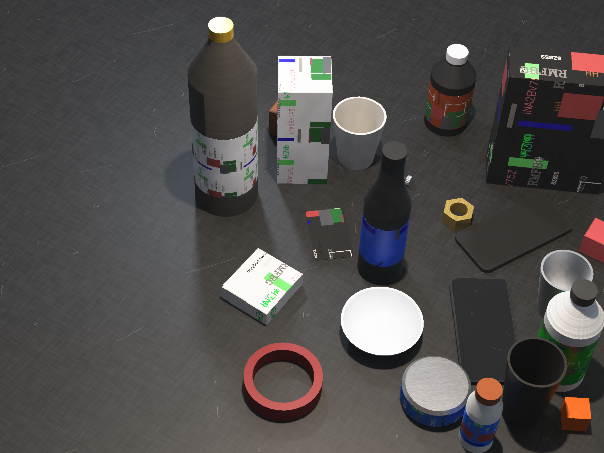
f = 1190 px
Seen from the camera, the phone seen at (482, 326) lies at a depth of 154 cm.
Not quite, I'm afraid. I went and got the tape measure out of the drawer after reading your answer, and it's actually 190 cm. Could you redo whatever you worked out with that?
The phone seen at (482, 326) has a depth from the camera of 190 cm.
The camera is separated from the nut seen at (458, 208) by 205 cm.
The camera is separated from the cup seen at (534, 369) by 178 cm.
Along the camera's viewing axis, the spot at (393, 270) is 194 cm out.
